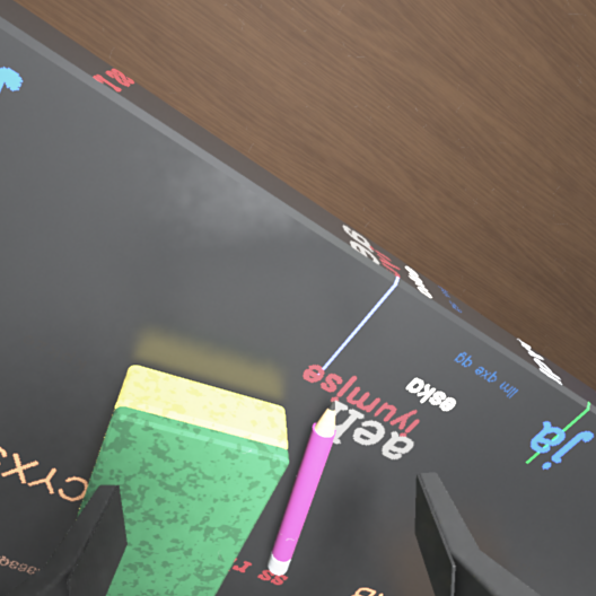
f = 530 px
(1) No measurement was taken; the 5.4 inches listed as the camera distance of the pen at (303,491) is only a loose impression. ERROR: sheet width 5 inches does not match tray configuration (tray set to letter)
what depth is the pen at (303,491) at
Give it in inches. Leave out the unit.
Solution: 8
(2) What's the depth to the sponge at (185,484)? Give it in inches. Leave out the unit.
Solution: 6.7
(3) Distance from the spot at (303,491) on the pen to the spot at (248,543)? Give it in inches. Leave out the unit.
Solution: 1.8
